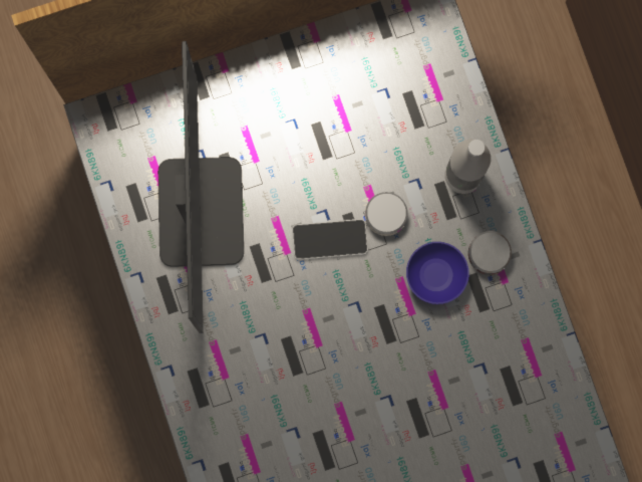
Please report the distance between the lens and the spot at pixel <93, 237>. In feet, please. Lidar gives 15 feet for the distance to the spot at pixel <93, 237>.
15 feet
